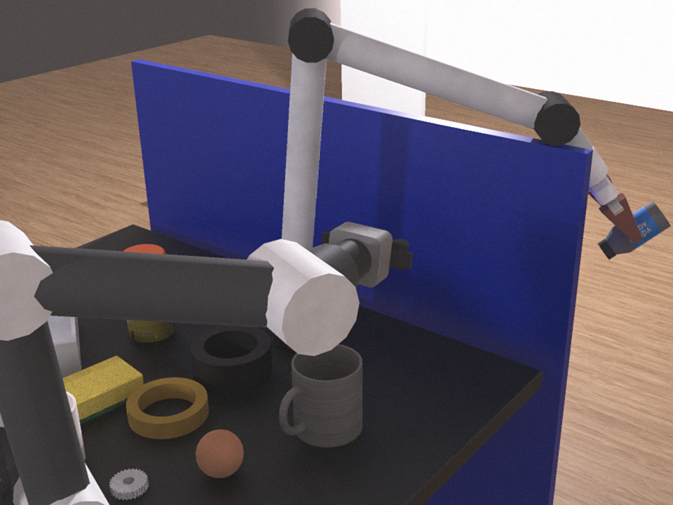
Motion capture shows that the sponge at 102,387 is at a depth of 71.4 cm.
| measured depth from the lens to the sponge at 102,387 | 71.4 cm. |
